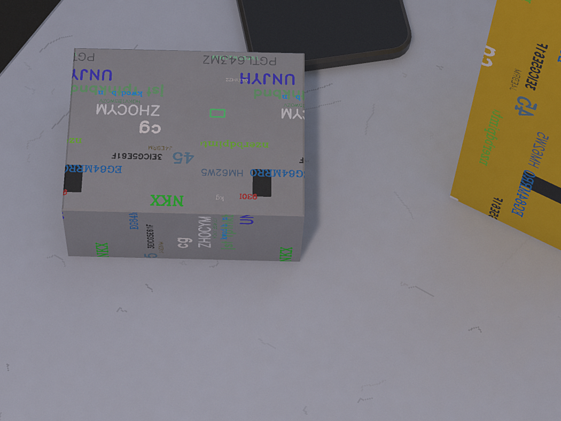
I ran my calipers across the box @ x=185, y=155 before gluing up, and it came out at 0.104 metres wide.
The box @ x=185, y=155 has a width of 0.104 metres.
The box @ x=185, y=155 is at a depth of 0.777 metres.
